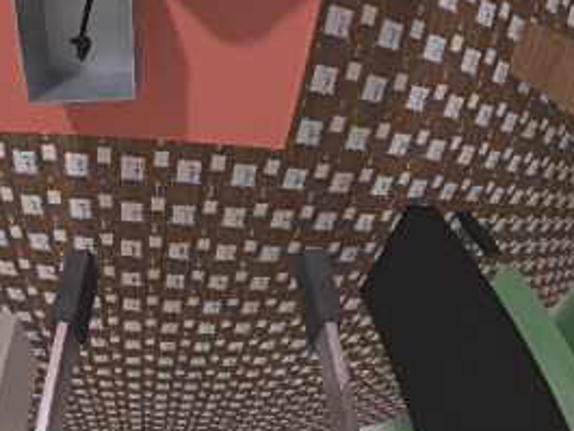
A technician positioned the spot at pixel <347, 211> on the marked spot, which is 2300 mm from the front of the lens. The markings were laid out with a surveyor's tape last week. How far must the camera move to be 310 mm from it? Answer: 1990 mm.
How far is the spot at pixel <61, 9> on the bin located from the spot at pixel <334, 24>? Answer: Around 1372 mm.
